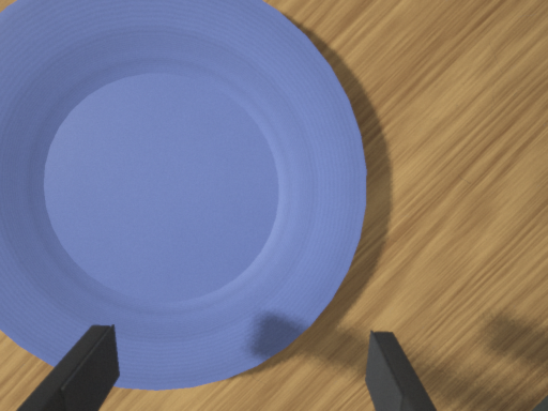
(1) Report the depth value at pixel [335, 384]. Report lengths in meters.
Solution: 0.202
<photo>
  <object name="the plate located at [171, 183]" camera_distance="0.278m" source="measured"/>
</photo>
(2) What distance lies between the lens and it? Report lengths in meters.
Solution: 0.278
